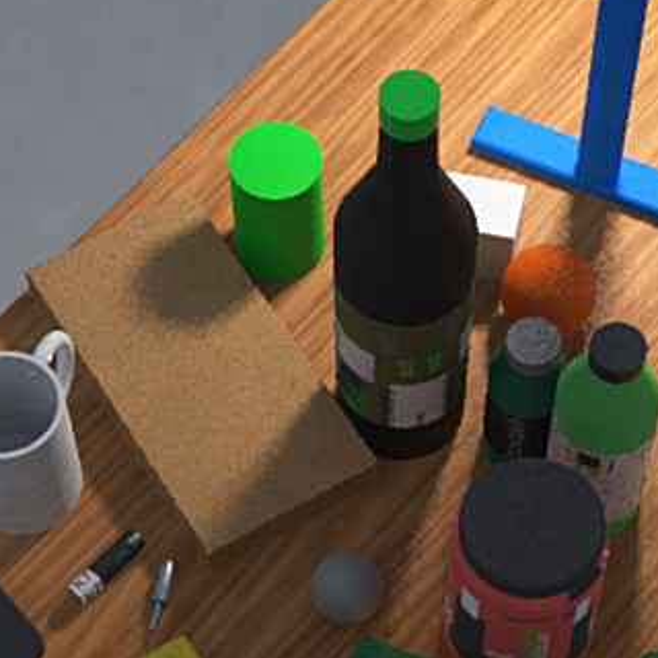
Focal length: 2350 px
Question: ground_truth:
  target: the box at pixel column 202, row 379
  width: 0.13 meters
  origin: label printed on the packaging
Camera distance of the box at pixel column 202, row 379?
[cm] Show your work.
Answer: Real size ≈ 13.0 cm (given)
Edges: (120, 428), (281, 324)
Apparent size = √((281 − 120)² + (428 − 324)²) = 192 px
Distance from the camera = focal length × real size ÷ apparent size = 2350 × 13.0 ÷ 192 = 159.1 cm
